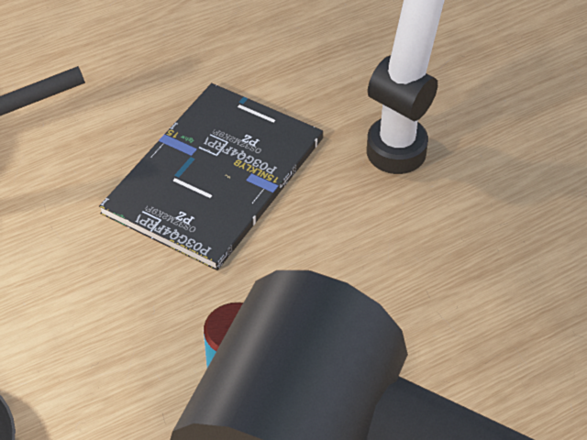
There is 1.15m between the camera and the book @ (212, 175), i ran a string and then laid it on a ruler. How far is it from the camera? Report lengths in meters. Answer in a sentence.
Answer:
In camera coordinates, the book @ (212, 175) has a depth of 1.15m.
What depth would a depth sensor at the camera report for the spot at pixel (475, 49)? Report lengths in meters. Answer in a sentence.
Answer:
In camera coordinates, the spot at pixel (475, 49) has a depth of 1.28m.
